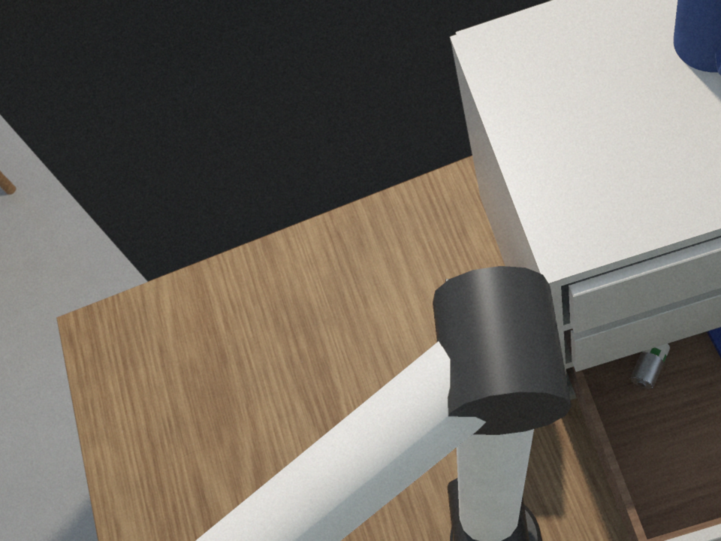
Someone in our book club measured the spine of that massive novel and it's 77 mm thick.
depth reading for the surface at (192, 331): 1244 mm
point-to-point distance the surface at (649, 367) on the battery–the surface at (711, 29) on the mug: 373 mm
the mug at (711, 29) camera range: 854 mm
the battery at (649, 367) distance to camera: 1064 mm
